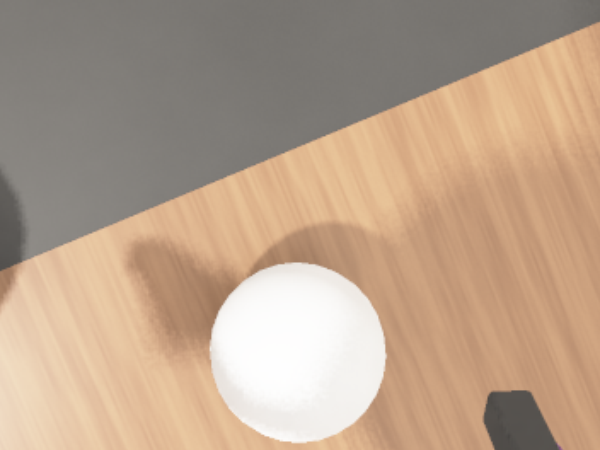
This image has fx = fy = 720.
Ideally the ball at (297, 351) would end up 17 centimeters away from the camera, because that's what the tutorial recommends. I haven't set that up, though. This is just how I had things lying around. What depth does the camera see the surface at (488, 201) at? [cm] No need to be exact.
19 centimeters.
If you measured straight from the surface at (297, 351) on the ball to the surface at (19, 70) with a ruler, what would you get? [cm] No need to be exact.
10 centimeters.
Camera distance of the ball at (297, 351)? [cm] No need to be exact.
15 centimeters.
